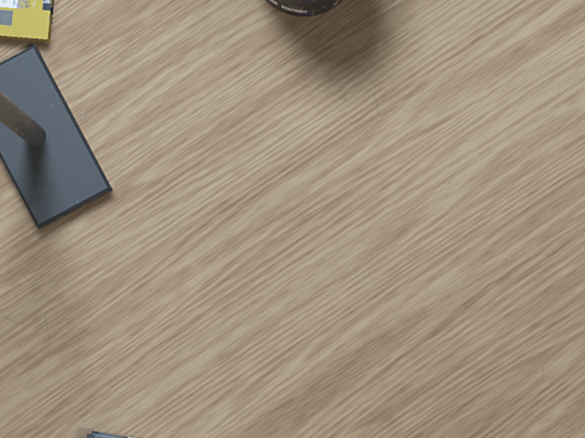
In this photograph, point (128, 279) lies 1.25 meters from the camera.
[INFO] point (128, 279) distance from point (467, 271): 0.23 meters
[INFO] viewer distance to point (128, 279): 1.25 meters
